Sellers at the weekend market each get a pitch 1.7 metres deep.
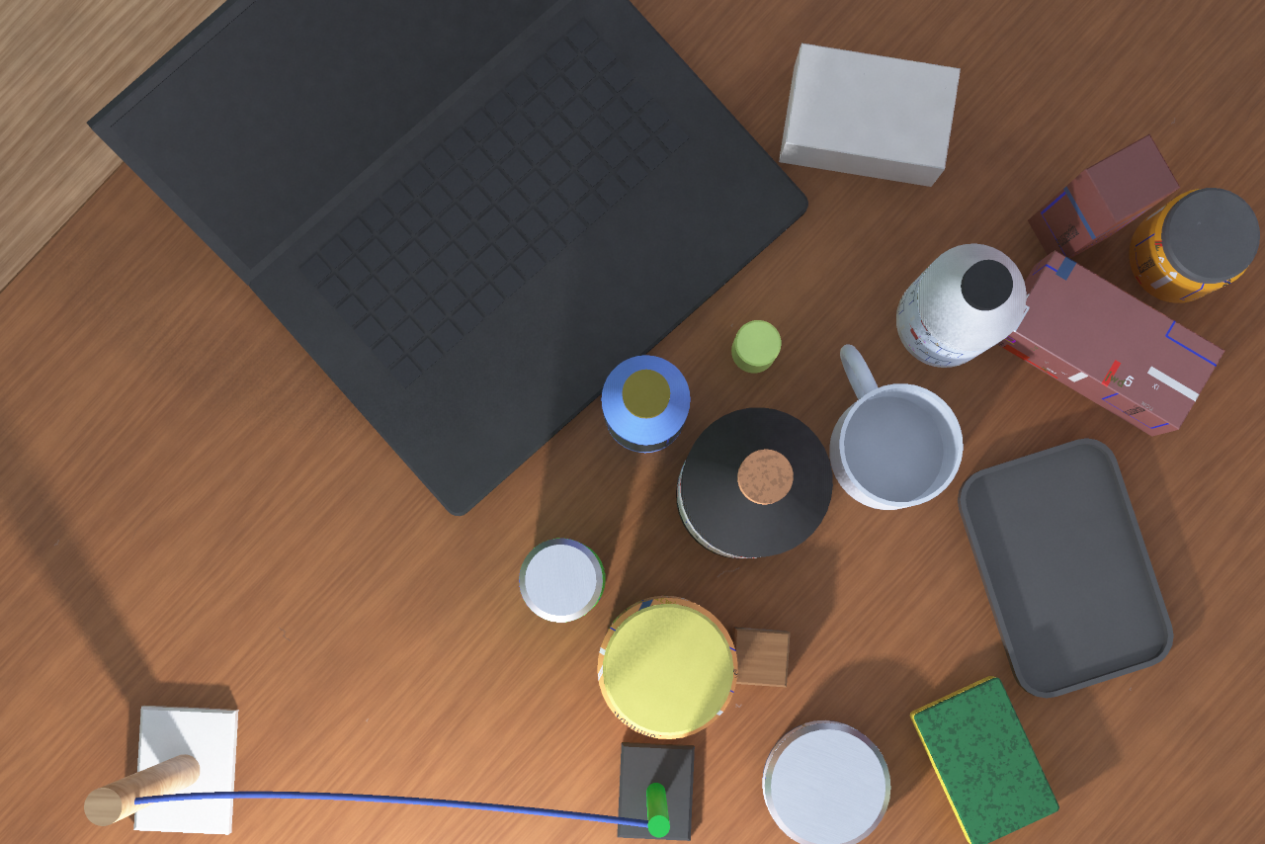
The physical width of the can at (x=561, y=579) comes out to 0.05 metres.
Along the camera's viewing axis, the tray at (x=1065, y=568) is 1.51 metres out.
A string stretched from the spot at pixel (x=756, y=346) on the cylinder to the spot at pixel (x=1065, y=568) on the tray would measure 0.27 metres.
